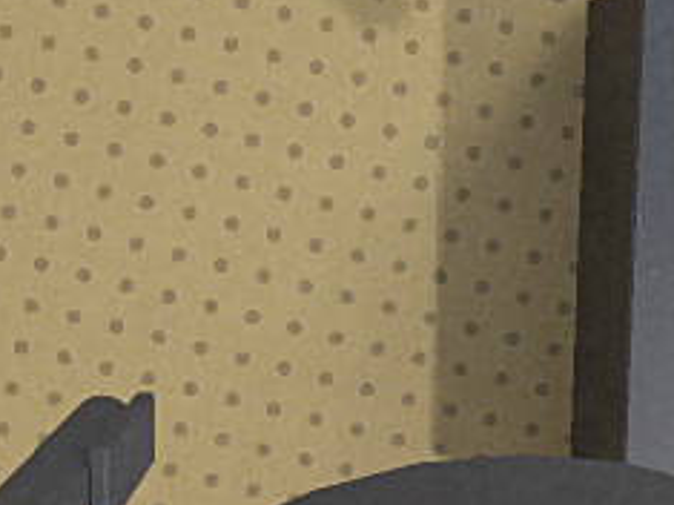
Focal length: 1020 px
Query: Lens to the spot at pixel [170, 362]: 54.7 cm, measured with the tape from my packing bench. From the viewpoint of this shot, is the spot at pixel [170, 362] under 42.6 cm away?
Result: No.
